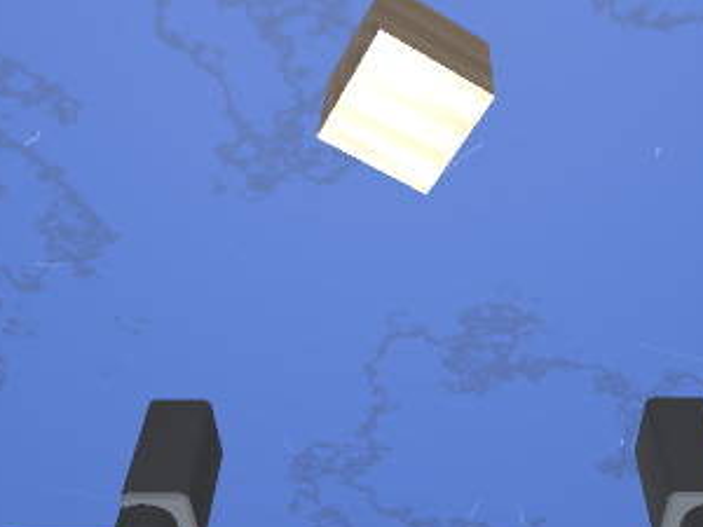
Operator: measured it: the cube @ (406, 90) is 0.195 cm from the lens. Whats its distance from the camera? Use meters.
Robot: About 0.195m, going by the photo. Is 0.195 cm a typo?
